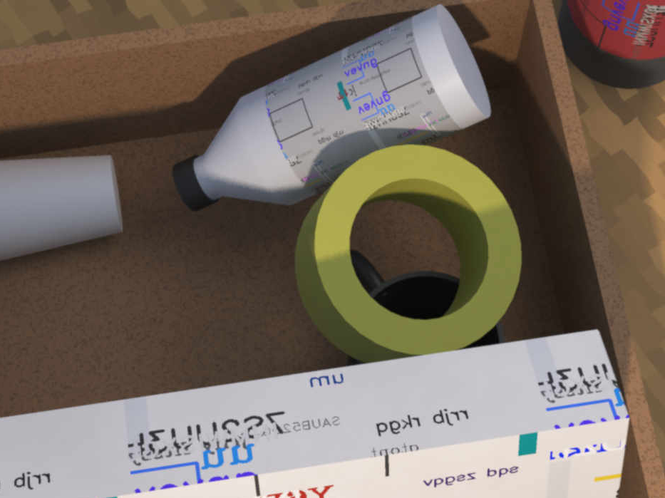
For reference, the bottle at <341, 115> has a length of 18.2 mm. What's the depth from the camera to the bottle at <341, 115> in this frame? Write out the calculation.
18.2 mm can't be right, so I'll go by the picture.
Real size ≈ 18.2 cm
Opposite edges: (178, 191), (472, 56)
Apparent size = sqrt((472 - 178)^2 + (191 - 56)^2) = 324 px
Focal length ≈ 1670 px
Depth = focal length * real size / apparent size = 1670 * 18.2 / 324 = 93.8 cm
